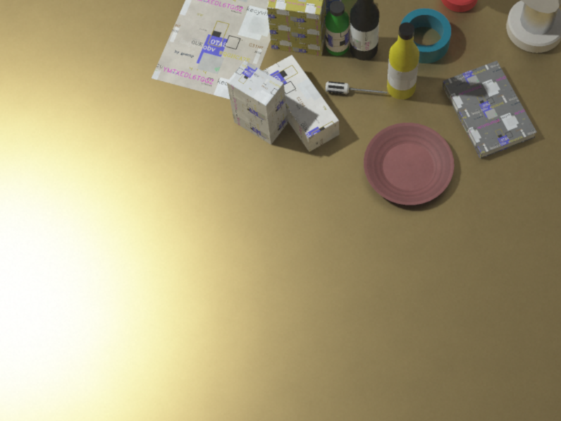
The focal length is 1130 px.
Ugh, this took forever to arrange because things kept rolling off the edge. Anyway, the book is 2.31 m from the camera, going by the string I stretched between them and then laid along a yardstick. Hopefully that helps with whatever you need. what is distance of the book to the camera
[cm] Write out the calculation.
Depth = 231.0 cm, as given
Answer: 231.0 cm
